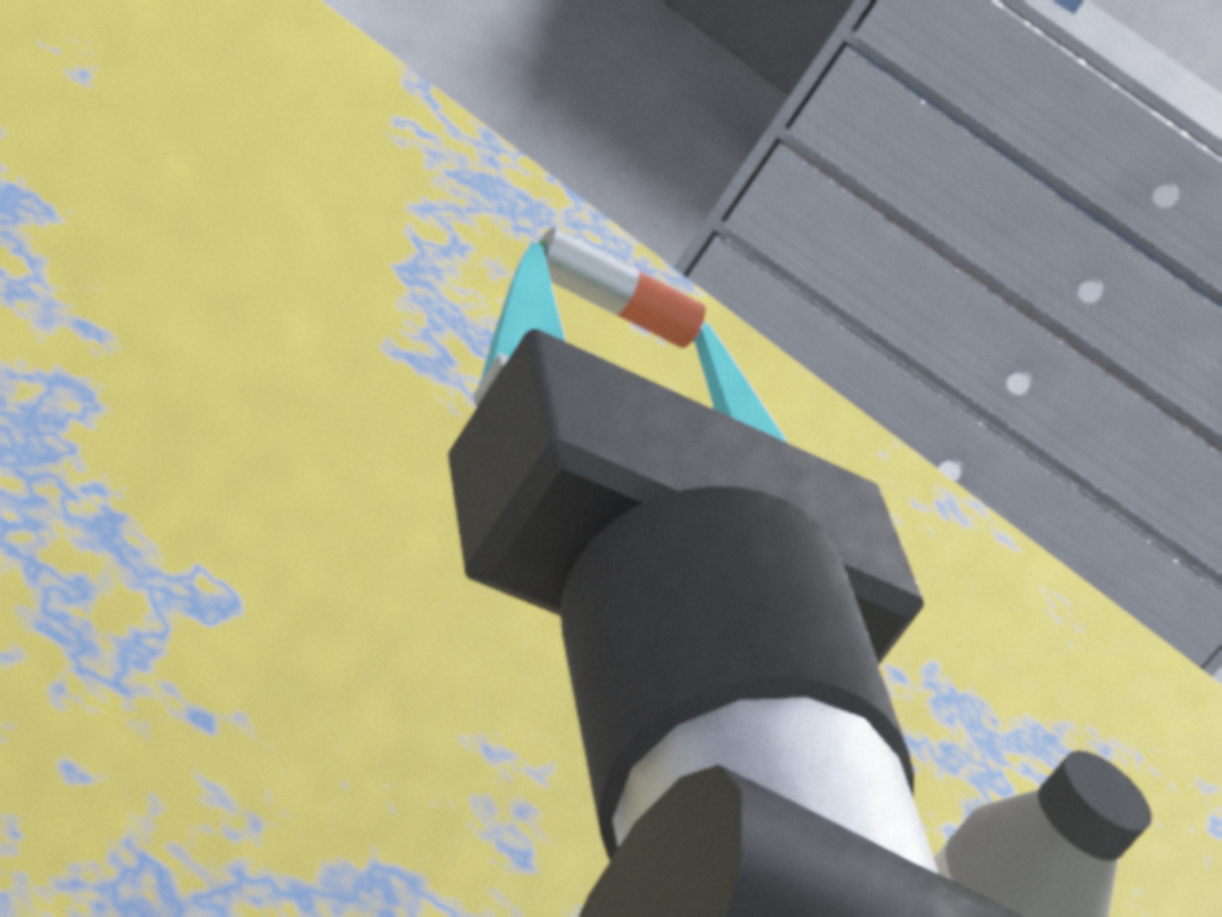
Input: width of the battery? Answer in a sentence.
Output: That'd be about 1.4 centimeters.
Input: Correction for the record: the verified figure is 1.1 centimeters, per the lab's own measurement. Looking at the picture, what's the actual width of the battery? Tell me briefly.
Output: 1.1 centimeters
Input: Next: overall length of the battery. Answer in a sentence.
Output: It's 4 centimeters long.
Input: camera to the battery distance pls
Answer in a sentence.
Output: That's 57.9 centimeters.
